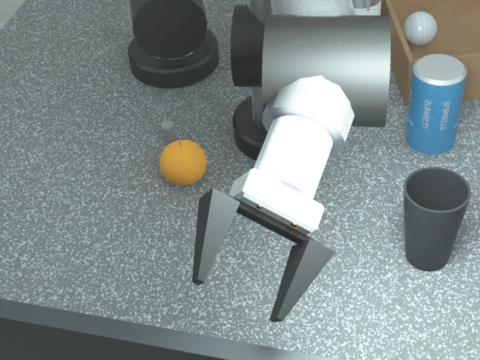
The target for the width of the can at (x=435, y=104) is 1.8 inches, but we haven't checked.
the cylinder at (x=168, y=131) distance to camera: 42.3 inches
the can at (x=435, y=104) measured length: 5.2 inches
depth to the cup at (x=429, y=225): 32.7 inches
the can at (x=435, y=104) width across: 2.5 inches
